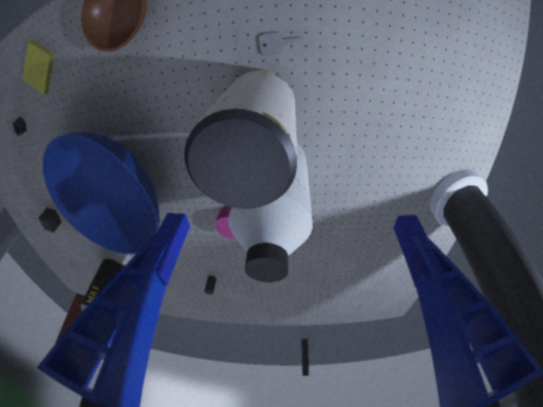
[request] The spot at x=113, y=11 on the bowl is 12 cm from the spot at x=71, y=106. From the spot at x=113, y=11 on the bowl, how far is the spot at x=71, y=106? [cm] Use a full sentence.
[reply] Measured point to point, the spot at x=113, y=11 on the bowl and the spot at x=71, y=106 are 12 cm apart.
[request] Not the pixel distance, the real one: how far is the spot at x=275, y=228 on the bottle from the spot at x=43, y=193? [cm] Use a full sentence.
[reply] The segment joining the spot at x=275, y=228 on the bottle and the spot at x=43, y=193 has a length of 41 cm.
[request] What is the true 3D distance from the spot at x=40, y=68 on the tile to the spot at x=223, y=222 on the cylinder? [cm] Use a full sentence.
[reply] The distance from the spot at x=40, y=68 on the tile to the spot at x=223, y=222 on the cylinder is 28.4 cm.
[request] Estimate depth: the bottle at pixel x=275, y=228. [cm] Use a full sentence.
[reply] The distance between the lens and the bottle at pixel x=275, y=228 is 14.9 cm.
